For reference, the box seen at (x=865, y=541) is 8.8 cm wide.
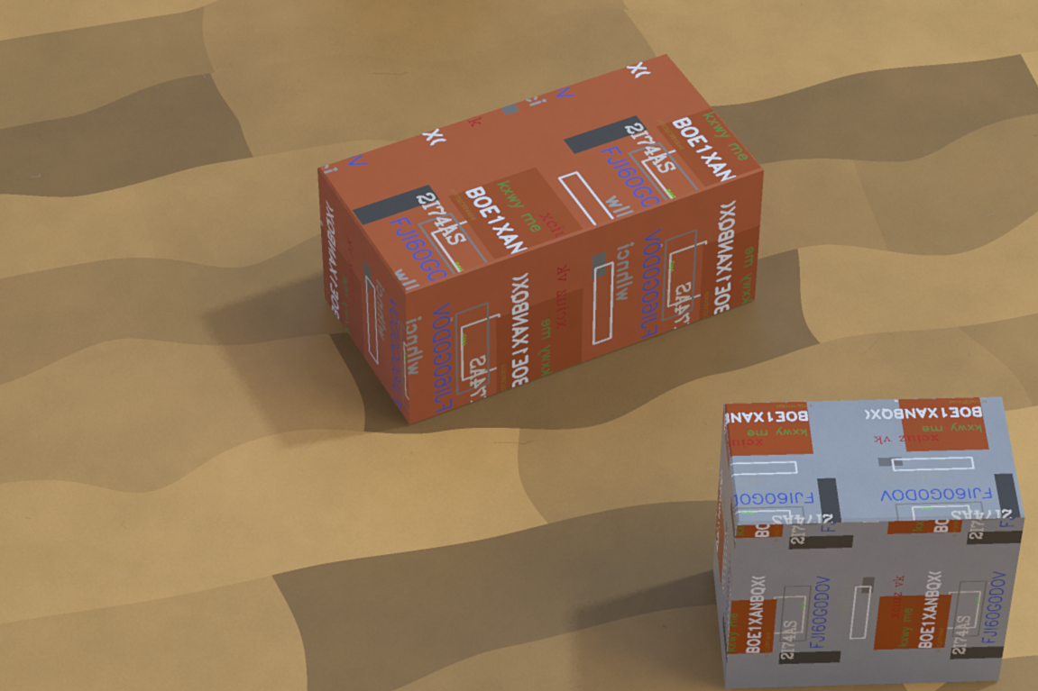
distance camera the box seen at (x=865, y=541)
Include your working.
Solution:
Actual size ~ 8.8 cm (from the question)
Edges: (714, 546), (1021, 538)
Size in pixels = sqrt((1021 - 714)**2 + (546 - 538)**2) = 307 px
Focal length ~ 3300 px
Distance = focal length * actual size / size in pixels = 3300 * 8.8 / 307 = 94.6 cm
